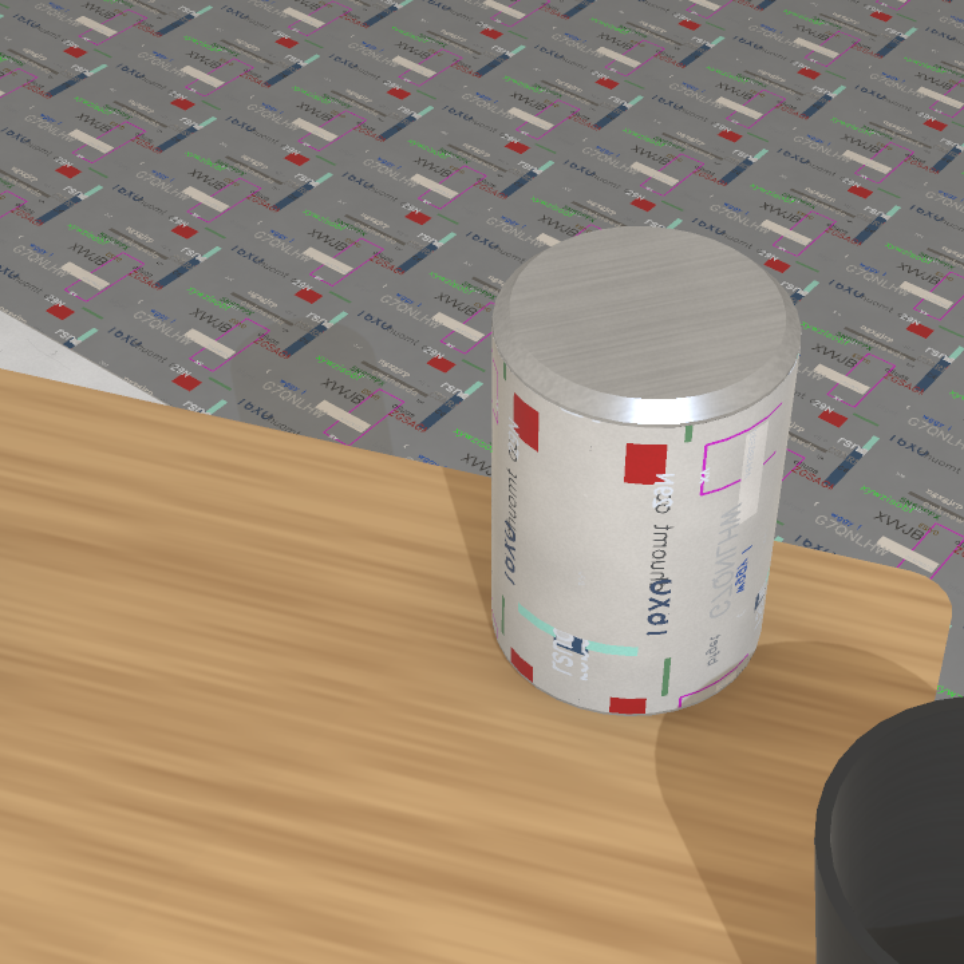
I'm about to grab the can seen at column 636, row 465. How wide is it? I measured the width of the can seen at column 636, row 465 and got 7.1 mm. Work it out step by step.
7.1 mm can't be right, so I'll go by the picture.
Depth: about 48.7 cm
Edge pixels: (492, 471), (782, 471)
Size in pixels = 782 - 492 = 290 px
Focal length: about 1980 px
Actual size = depth * size in pixels / focal length = 48.7 * 290 / 1980 = 7.1 cm
